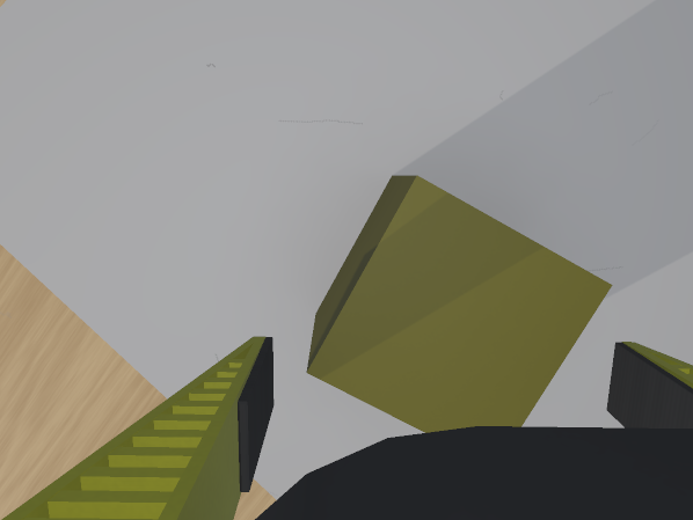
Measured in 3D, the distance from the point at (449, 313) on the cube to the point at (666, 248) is 9.6 centimeters.
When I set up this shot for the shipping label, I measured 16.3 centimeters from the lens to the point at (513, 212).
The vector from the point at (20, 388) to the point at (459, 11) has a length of 18.6 centimeters.
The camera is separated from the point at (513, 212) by 16.3 centimeters.
